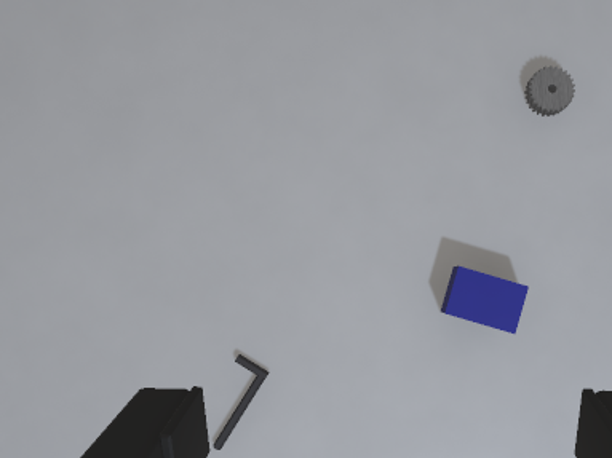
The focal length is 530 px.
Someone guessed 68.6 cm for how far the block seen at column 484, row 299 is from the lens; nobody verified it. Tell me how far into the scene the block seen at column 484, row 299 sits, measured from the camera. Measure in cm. 37.8 cm
